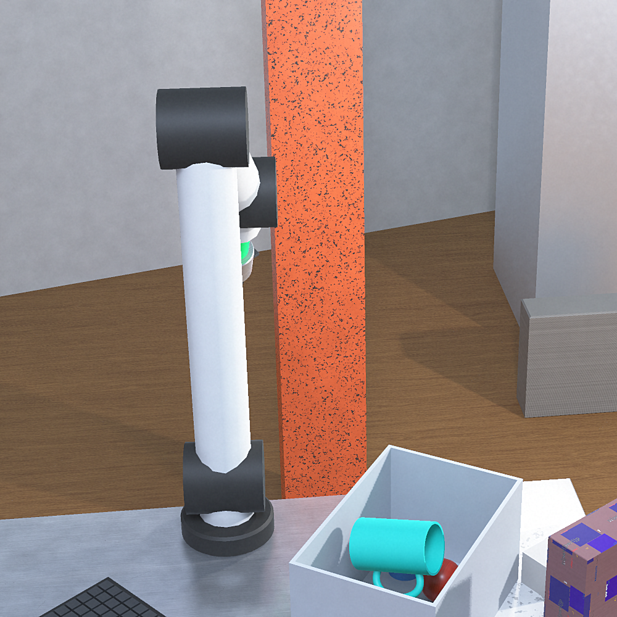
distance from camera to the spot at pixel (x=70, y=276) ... 4.7m
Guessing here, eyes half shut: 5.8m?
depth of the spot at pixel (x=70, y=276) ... 4.7m
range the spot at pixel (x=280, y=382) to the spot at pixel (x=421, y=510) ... 1.1m
